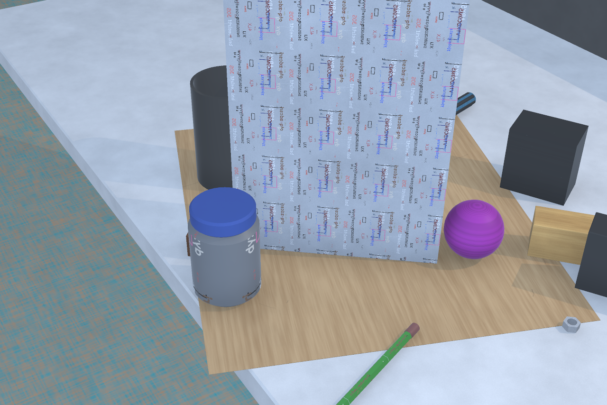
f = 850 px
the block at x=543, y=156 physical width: 3.1 in
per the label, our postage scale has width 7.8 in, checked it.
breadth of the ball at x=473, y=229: 2.2 in
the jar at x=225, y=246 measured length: 4.1 in
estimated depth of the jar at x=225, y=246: 28 in
